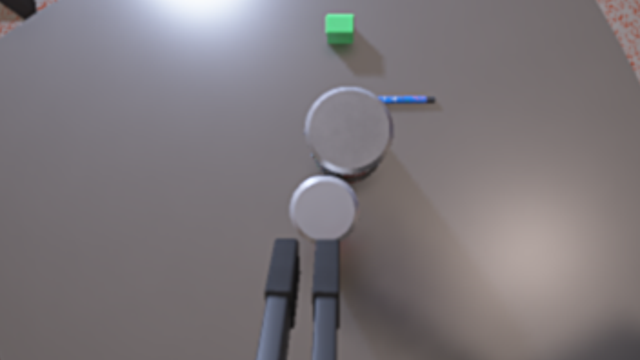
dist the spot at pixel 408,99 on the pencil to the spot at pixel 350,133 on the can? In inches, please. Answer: About 5.3 inches.
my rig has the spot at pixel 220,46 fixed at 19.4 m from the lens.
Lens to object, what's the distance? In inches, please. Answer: I think there's been a mix-up: it looks like 19.4 inches, not 19.4 m.
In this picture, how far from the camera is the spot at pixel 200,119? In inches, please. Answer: About 19.1 inches.
